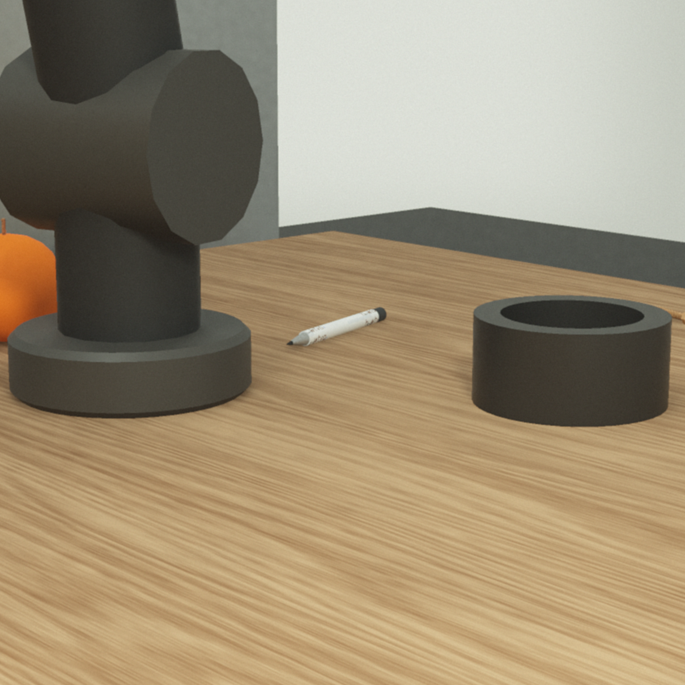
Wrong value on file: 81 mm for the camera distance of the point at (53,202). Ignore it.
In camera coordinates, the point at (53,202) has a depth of 843 mm.
